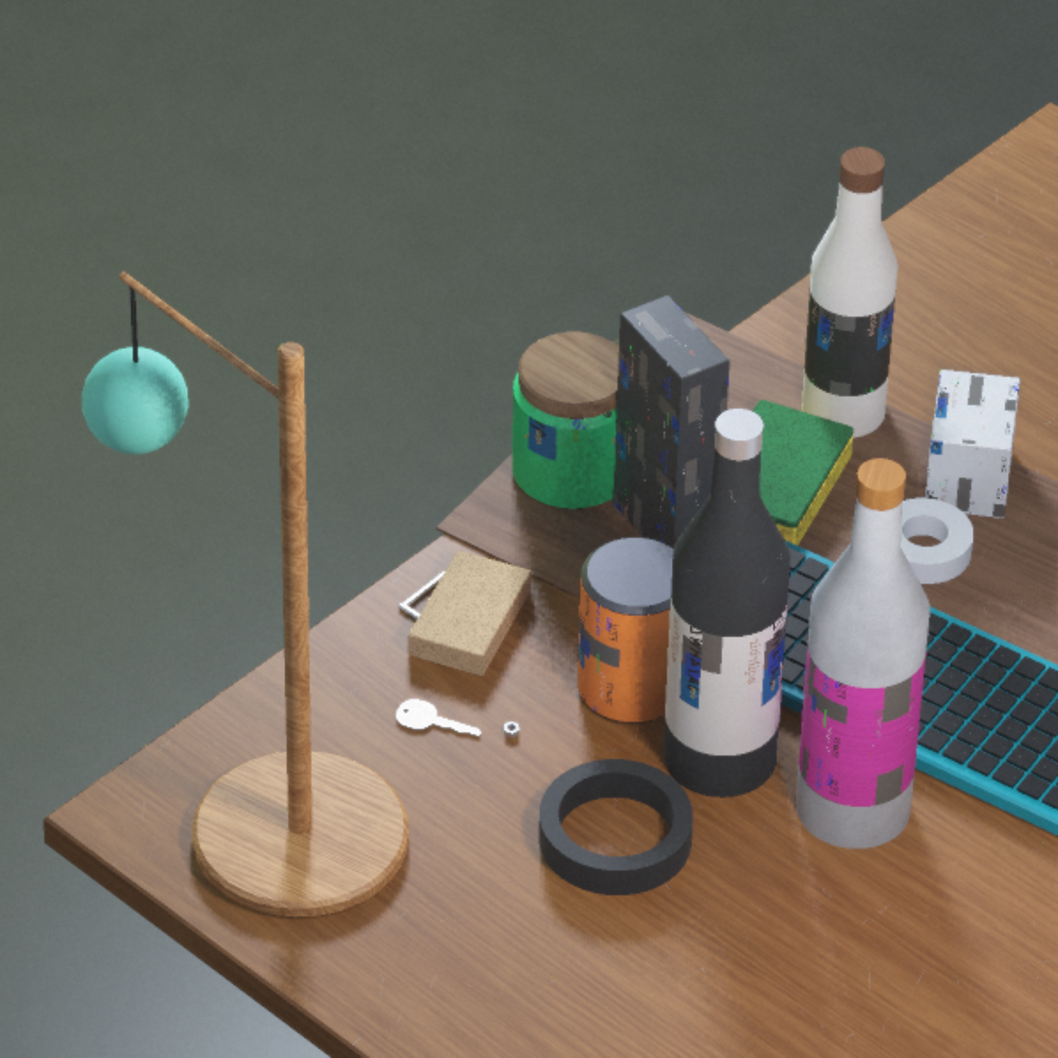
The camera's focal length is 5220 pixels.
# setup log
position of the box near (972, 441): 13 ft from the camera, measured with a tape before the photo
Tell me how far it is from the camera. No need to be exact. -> It's 13 ft away.
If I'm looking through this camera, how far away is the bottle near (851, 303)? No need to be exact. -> Depth: 13 ft.
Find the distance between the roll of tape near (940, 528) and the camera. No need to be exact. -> 13 ft from the camera.
